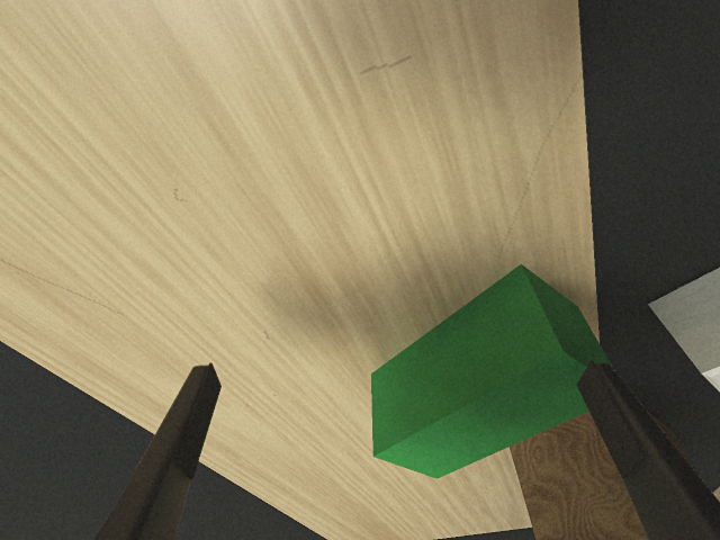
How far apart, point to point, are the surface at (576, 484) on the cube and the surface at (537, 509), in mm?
22mm
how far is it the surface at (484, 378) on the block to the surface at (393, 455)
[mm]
49mm
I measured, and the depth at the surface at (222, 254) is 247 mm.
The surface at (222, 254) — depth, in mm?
247mm
